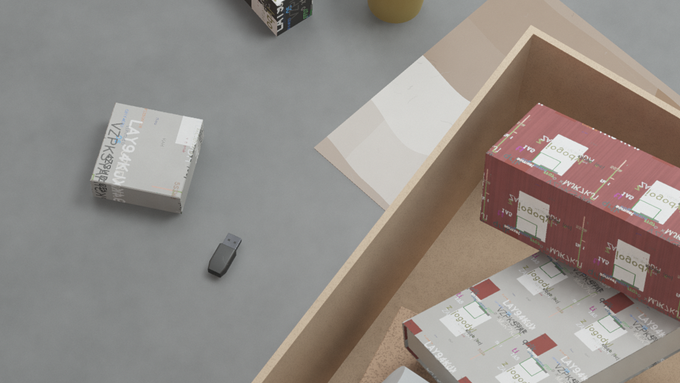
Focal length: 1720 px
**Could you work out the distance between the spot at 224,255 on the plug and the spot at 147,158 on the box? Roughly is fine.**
10 cm

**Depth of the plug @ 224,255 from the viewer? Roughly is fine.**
136 cm

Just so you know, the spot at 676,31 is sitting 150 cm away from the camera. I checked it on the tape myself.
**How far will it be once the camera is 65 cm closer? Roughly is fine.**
85 cm

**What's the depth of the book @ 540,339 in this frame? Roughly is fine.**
120 cm

